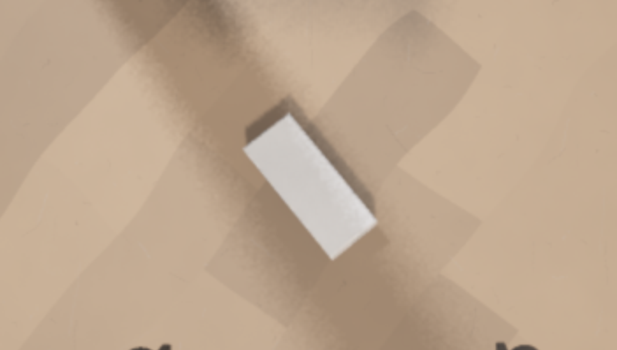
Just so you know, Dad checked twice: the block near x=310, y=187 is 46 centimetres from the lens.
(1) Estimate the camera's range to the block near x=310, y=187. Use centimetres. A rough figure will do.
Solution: 46 centimetres
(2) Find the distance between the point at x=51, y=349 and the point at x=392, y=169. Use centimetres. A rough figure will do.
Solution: 24 centimetres
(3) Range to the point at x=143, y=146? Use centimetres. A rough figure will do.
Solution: 50 centimetres
